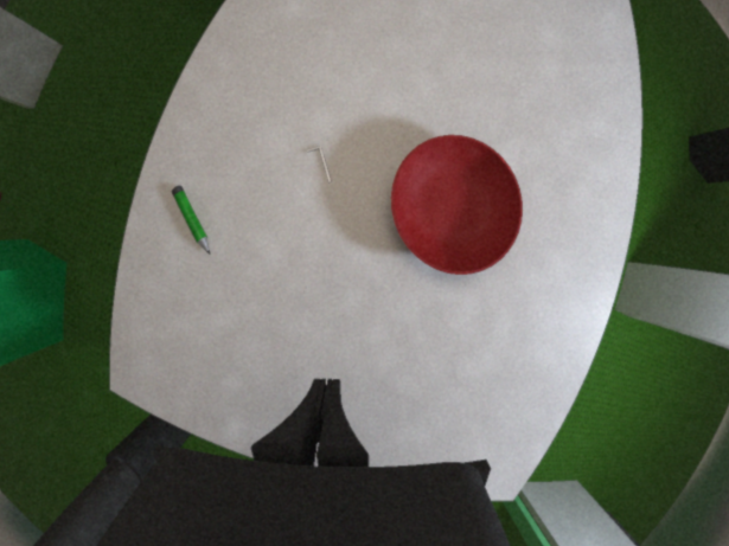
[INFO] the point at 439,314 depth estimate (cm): 32.6
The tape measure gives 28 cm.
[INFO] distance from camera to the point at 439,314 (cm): 28
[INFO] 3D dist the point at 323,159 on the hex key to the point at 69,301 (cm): 136.5
